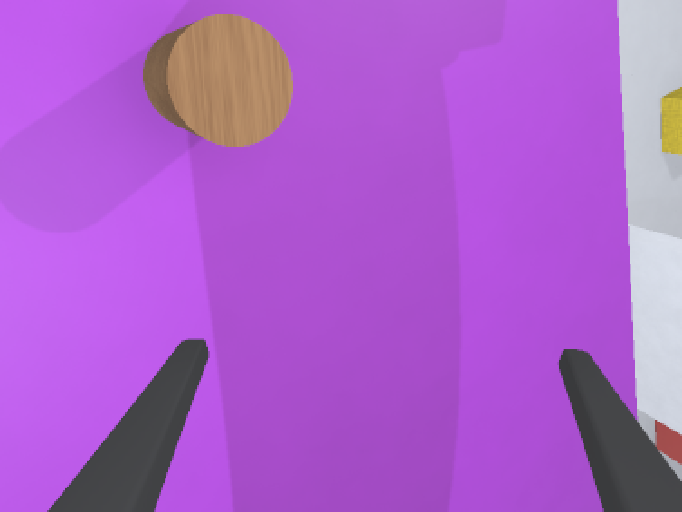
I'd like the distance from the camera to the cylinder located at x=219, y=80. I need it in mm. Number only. 191
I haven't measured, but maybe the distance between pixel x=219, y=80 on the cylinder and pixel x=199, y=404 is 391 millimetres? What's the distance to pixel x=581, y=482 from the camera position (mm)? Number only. 536
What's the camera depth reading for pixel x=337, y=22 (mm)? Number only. 278
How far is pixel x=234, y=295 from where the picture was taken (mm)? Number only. 298
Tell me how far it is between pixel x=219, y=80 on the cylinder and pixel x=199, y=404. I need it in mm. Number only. 197
